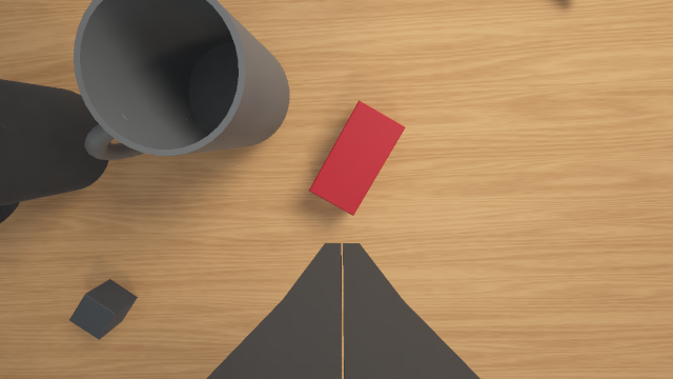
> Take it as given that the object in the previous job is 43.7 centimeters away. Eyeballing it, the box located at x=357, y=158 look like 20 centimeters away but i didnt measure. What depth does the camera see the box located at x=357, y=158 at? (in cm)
22.9 centimeters
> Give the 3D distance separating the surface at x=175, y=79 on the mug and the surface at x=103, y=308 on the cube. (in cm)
18.3 centimeters
